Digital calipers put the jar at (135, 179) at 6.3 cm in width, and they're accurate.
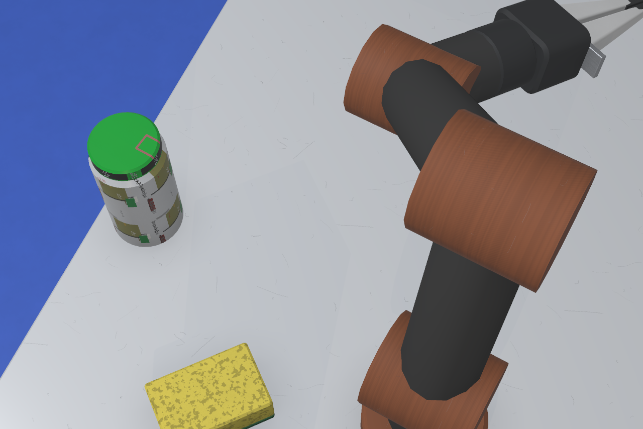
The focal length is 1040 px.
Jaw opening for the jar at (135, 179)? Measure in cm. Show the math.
Real span = 6.3 cm (given)
There's nothing to calculate: the width is 6.3 cm.
